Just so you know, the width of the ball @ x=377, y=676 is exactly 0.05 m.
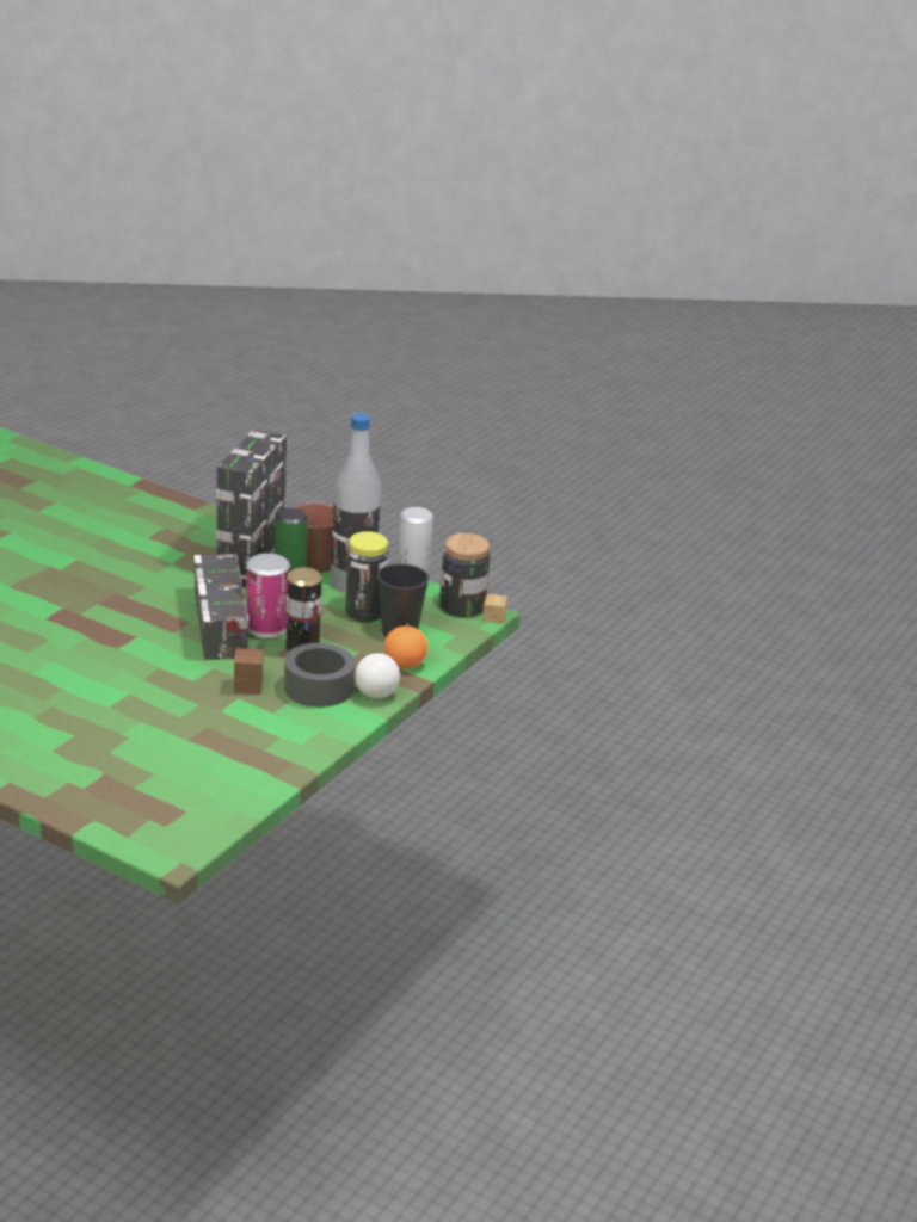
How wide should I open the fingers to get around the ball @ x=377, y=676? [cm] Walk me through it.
True span ≈ 5.0 cm, as given
There's nothing to calculate: the width is 5.0 cm.
